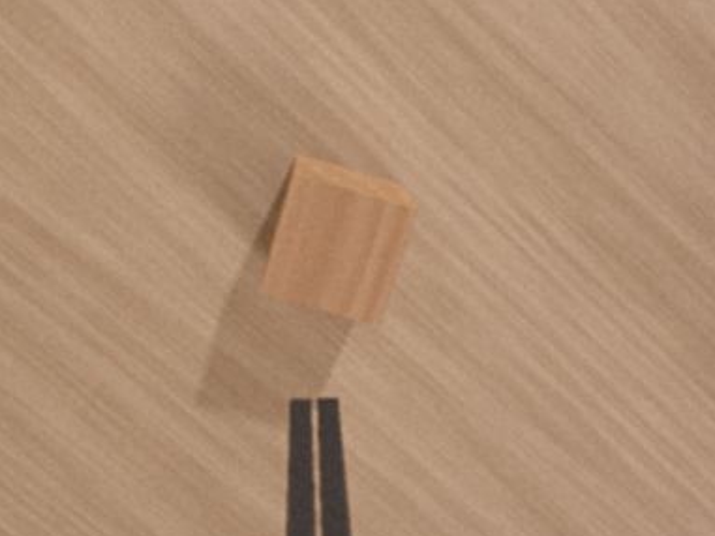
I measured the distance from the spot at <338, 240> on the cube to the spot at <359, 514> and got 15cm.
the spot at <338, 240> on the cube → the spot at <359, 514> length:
15cm
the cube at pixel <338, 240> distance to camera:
28.5cm
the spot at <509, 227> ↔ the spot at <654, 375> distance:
9.4cm
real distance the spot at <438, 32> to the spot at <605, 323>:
14.4cm
